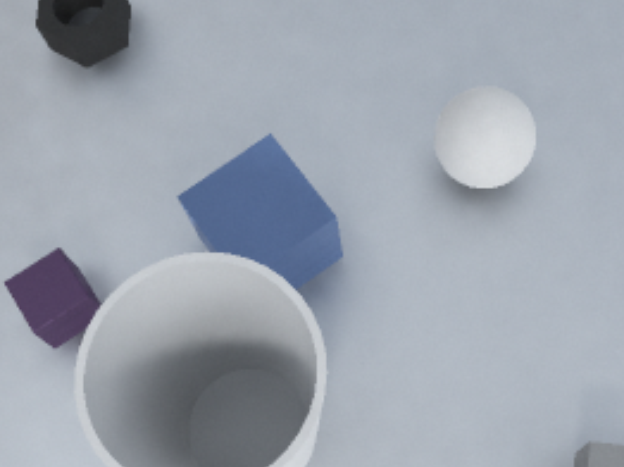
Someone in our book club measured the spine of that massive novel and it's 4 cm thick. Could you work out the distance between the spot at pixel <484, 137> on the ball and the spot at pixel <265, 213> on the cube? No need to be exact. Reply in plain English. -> The segment joining the spot at pixel <484, 137> on the ball and the spot at pixel <265, 213> on the cube has a length of 9 cm.
